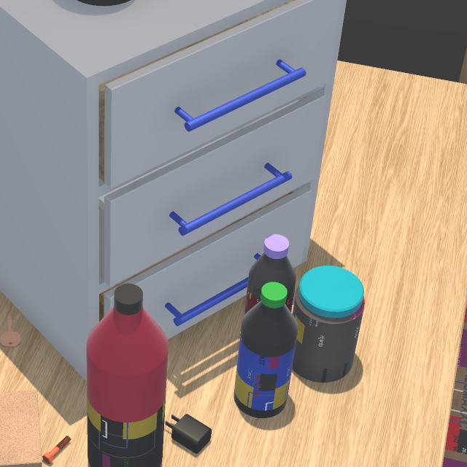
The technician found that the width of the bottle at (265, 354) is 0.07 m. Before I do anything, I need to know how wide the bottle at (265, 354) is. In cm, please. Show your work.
True size ≈ 7.0 cm (given)
So the width is 7.0 cm.
